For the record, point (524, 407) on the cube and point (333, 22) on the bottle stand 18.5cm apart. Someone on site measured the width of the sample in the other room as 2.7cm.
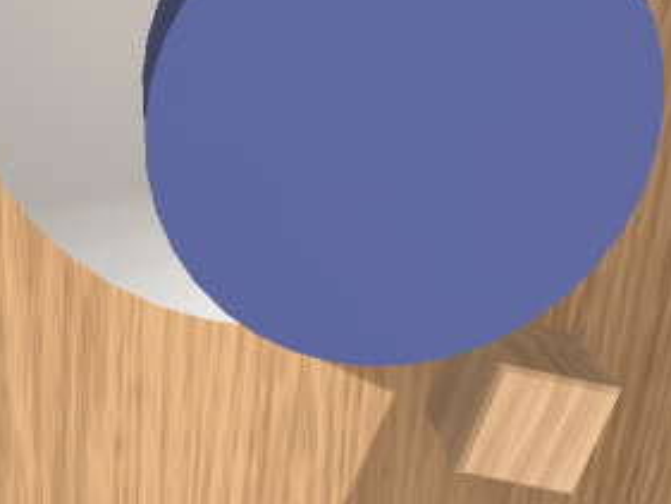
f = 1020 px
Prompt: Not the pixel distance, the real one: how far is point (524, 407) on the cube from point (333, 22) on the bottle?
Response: 18.5cm

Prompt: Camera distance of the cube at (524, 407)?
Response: 23.8cm

